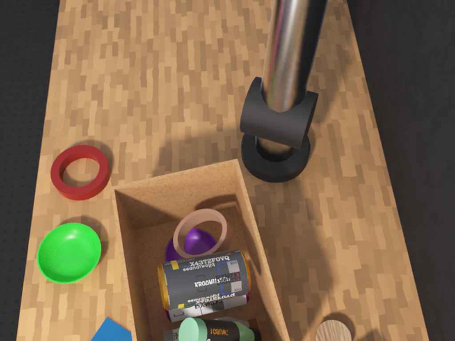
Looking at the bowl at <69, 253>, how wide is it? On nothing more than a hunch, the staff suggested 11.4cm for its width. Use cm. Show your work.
Distance ≈ 89.2 cm
Opposite edges: (41, 271), (96, 234)
Size in pixels = √((96 - 41)² + (271 - 234)²) = 66 px
Focal length ≈ 520 px
Actual size = distance · size in pixels / focal length = 89.2 · 66 / 520 = 11.3 cm
